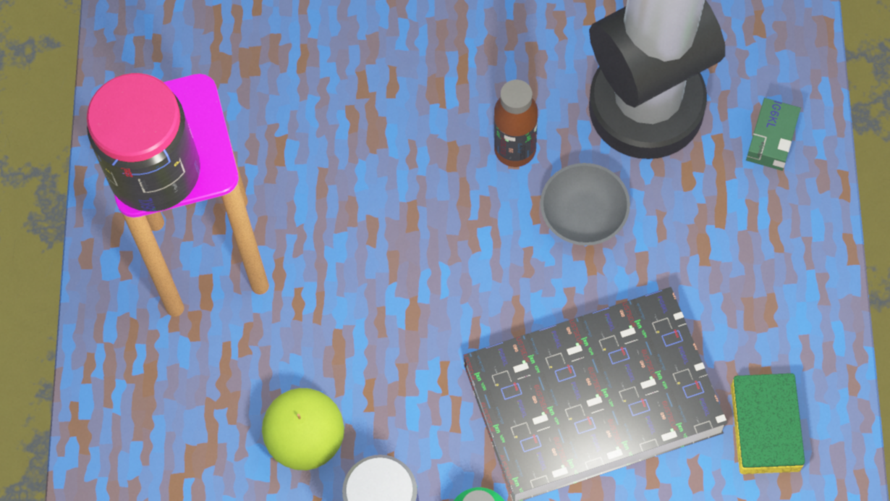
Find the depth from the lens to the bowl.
1.94 m.
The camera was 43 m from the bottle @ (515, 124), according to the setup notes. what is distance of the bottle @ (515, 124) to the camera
I think there's been a mix-up: it looks like 1.88 m, not 43 m.
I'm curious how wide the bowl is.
0.09 m.
